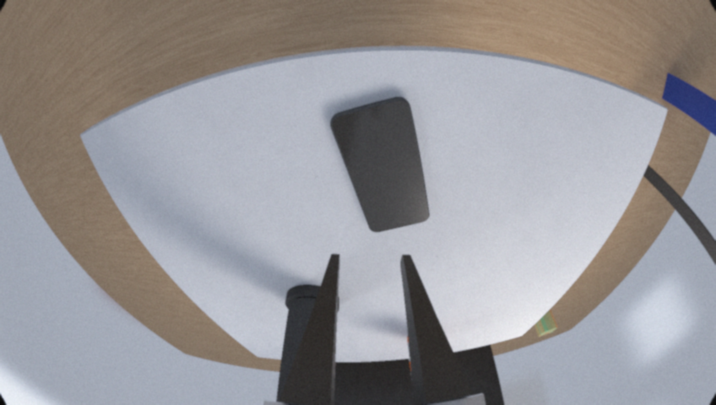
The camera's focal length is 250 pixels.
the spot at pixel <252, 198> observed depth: 10.3 inches
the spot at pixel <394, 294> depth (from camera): 15.4 inches
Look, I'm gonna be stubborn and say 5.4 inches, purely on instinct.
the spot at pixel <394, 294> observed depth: 15.4 inches
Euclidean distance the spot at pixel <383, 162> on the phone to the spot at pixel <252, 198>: 5.8 inches
